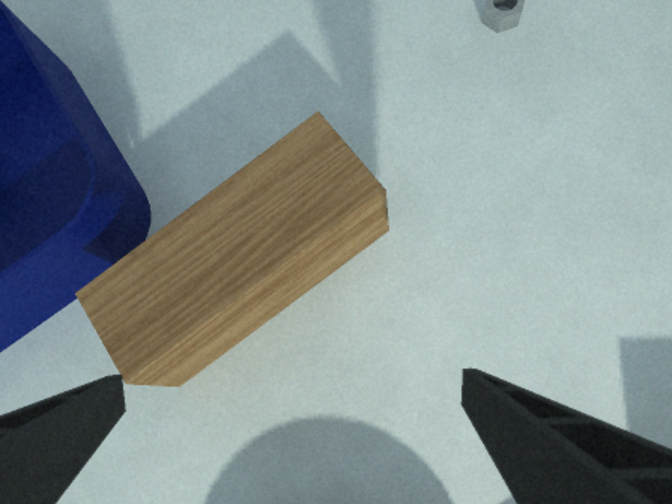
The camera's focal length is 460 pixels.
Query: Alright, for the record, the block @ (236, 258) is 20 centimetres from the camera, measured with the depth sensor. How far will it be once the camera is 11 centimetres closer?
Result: 9 centimetres
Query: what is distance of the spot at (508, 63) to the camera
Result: around 27 centimetres
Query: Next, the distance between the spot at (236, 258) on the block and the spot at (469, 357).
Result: around 12 centimetres
